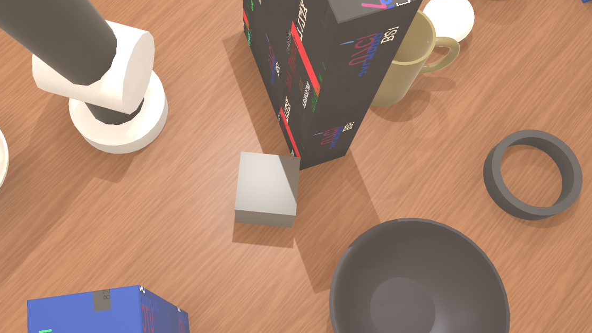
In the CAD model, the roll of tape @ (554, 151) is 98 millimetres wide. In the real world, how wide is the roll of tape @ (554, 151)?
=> 98 millimetres
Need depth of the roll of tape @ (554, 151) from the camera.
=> 622 millimetres
